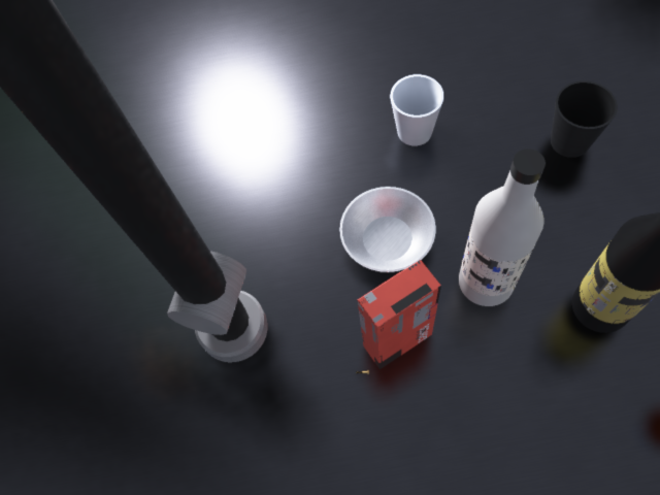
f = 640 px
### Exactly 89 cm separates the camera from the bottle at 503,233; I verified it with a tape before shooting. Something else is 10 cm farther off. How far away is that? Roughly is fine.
99 cm

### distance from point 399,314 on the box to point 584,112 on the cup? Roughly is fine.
62 cm

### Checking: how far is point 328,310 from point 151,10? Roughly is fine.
87 cm

